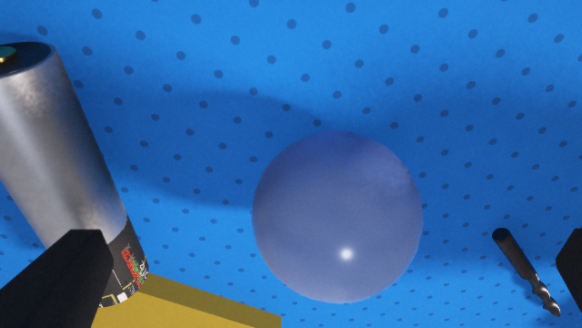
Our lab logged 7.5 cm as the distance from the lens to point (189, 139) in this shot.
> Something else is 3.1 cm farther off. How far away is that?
10.6 cm
